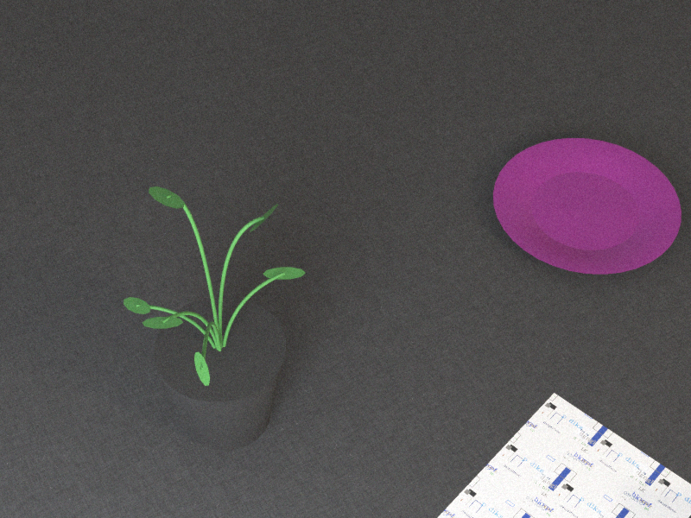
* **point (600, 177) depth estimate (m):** 1.74
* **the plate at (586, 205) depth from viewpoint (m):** 1.7
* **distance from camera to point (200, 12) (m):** 1.98
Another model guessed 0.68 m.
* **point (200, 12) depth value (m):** 1.98
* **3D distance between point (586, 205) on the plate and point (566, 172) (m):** 0.07
